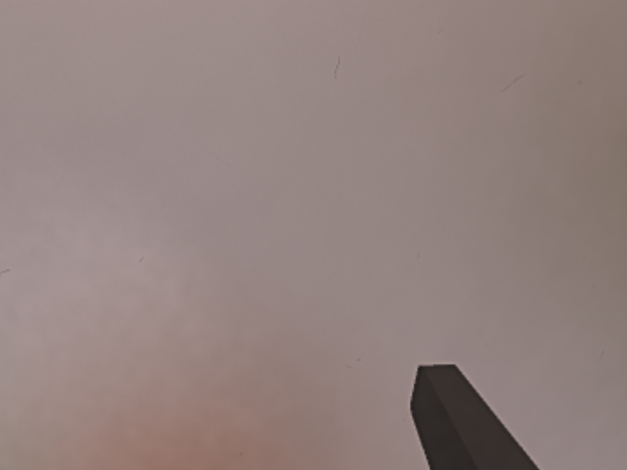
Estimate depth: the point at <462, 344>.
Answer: The point at <462, 344> has a depth from the camera of 356 mm.
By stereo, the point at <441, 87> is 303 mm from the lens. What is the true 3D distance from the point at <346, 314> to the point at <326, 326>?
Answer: The 3D distance between the point at <346, 314> and the point at <326, 326> comes to 10 mm.
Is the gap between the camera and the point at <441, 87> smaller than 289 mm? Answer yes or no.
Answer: No
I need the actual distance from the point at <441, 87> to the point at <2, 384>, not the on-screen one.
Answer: The vector from the point at <441, 87> to the point at <2, 384> has a length of 187 mm.
